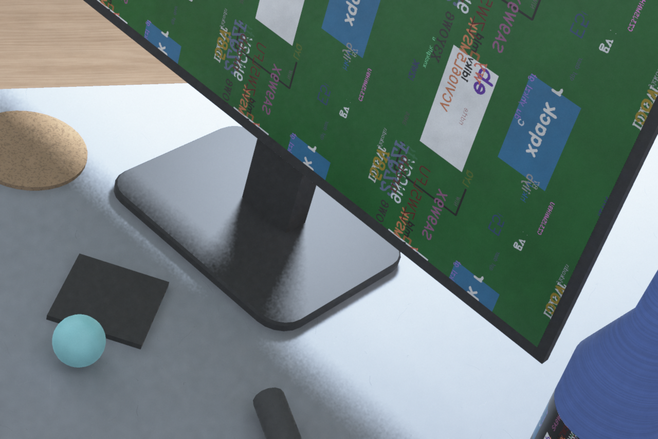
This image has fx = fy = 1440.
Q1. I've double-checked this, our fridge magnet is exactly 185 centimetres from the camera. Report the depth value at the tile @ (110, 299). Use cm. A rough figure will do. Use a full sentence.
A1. The tile @ (110, 299) has a depth from the camera of 114 centimetres.

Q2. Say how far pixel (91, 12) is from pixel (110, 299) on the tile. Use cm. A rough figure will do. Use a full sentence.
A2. Measured point to point, pixel (110, 299) on the tile and pixel (91, 12) are 151 centimetres apart.

